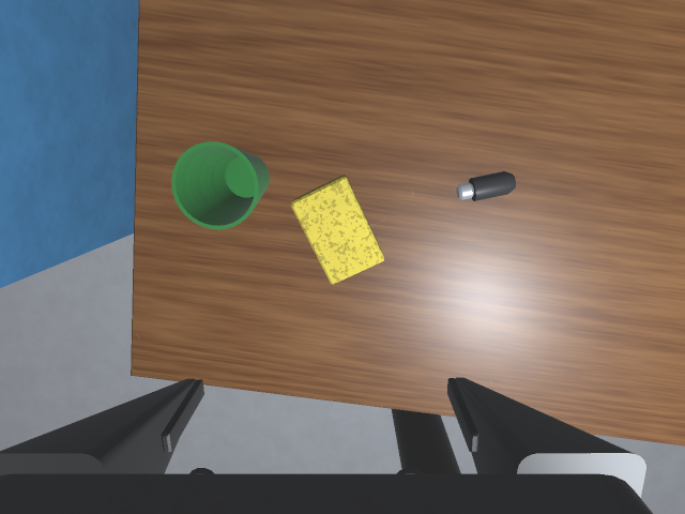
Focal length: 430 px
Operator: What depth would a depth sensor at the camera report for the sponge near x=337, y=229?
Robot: 405 millimeters.
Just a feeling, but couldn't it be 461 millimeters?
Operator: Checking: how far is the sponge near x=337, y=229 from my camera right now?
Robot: 405 millimeters.
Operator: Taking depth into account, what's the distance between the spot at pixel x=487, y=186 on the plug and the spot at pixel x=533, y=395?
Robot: 247 millimeters.
